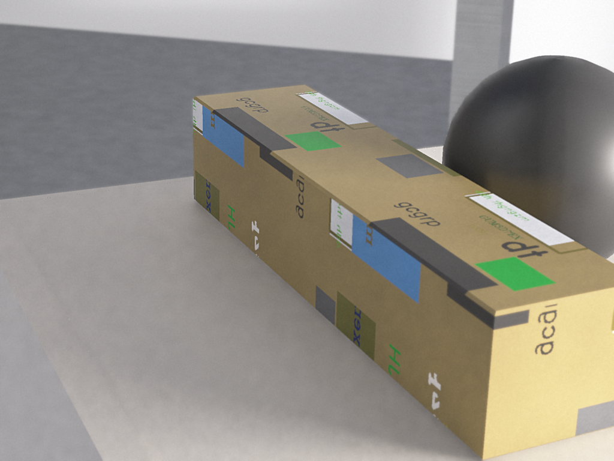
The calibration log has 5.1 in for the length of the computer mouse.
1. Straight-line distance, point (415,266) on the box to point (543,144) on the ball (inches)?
Around 2.8 in.
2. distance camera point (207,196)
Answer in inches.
Around 17.3 in.
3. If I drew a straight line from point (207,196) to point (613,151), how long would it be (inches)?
Around 5.6 in.
